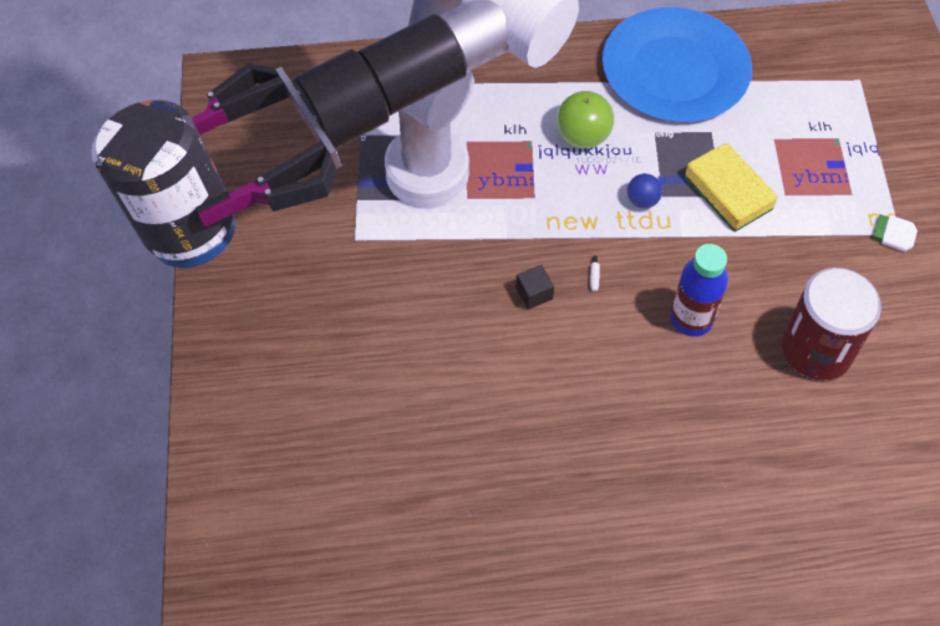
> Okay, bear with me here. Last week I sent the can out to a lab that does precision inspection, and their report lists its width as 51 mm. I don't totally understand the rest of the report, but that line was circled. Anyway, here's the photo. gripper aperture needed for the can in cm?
5.1 cm.
